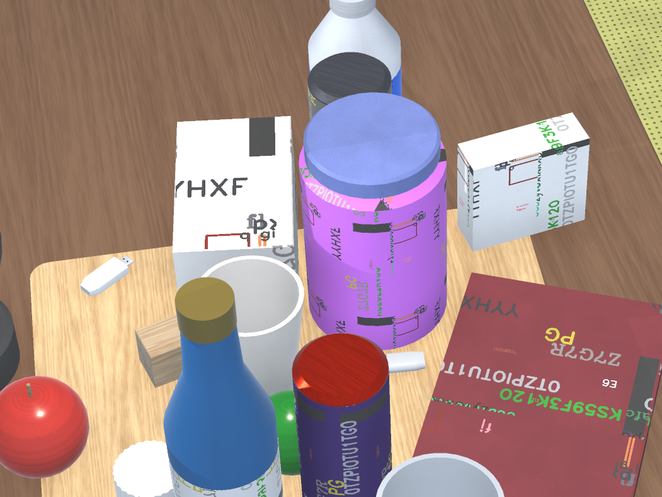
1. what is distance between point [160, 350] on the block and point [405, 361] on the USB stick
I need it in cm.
15.4
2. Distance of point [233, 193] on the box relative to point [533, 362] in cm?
21.7
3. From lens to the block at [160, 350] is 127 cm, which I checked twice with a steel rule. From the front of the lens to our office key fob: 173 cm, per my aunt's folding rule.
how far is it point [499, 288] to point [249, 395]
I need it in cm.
30.2
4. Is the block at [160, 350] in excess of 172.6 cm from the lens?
no
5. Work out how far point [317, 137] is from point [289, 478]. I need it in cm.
20.6
